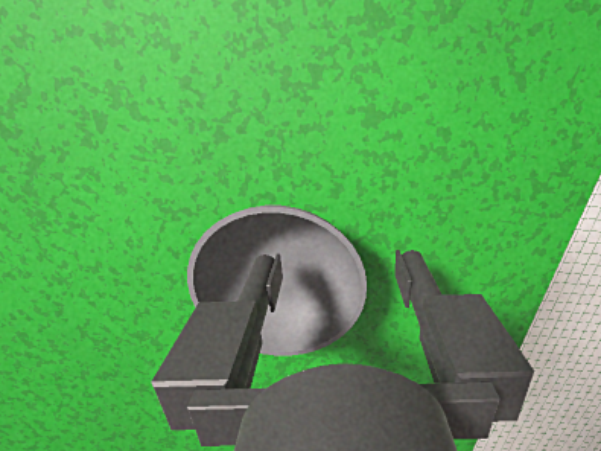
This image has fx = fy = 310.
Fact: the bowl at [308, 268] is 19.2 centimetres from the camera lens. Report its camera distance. 19.2 centimetres from the camera.
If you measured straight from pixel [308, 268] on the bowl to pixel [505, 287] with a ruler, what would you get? Straight line: 13 centimetres.
